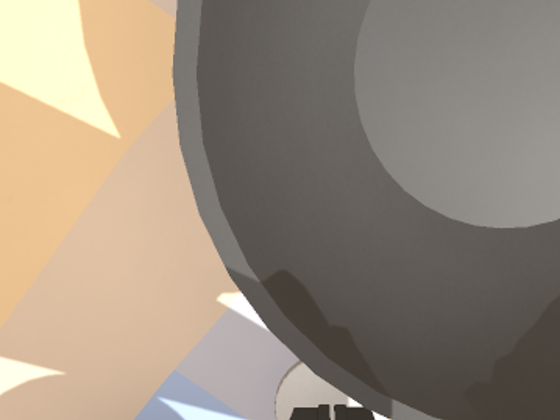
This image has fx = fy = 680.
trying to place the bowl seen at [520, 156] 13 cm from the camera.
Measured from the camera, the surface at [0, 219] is 13.2 cm away.
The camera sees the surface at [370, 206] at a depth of 11.9 cm.
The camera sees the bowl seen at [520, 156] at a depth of 12 cm.
